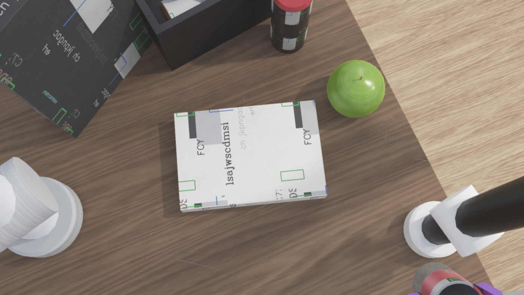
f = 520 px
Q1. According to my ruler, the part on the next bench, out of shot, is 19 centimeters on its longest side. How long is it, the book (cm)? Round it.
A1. 20 centimeters

